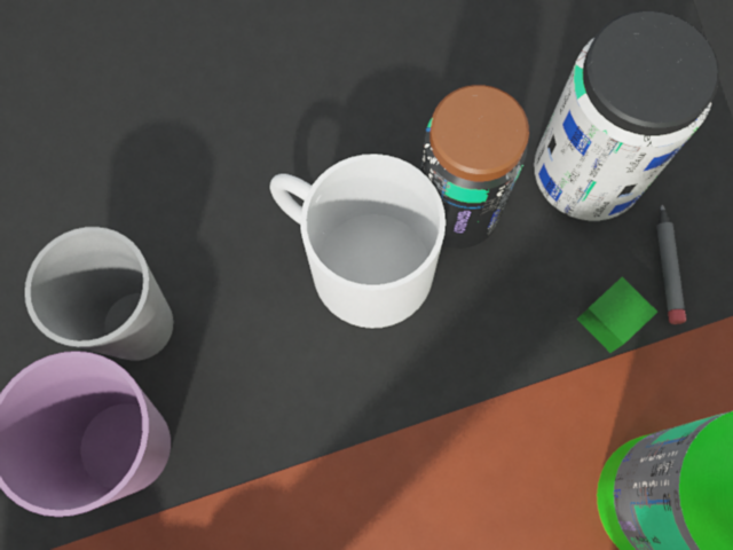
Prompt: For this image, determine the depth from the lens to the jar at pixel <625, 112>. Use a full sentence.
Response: Along the camera's viewing axis, the jar at pixel <625, 112> is 462 millimetres out.

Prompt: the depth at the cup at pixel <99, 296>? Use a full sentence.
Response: The distance between the lens and the cup at pixel <99, 296> is 565 millimetres.

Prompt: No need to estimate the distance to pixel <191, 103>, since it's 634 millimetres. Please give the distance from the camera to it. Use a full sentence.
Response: The distance between the lens and pixel <191, 103> is 634 millimetres.

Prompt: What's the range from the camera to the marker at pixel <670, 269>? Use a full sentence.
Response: Along the camera's viewing axis, the marker at pixel <670, 269> is 582 millimetres out.

